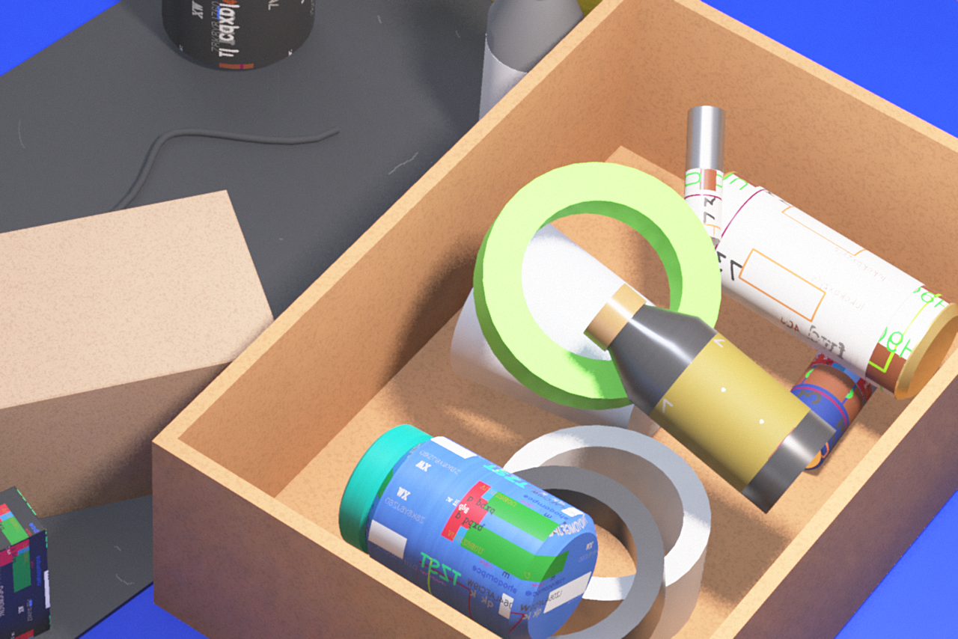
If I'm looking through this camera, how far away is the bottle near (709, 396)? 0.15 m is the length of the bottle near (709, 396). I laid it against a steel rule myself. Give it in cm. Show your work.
True size = 15.0 cm (your figure)
Endpoints: (602, 307), (801, 472)
Size in pixels = √((801 - 602)² + (472 - 307)²) = 259 px
Focal length ≈ 3880 px
Distance = focal length × true size / size in pixels = 3880 × 15.0 / 259 = 224.7 cm
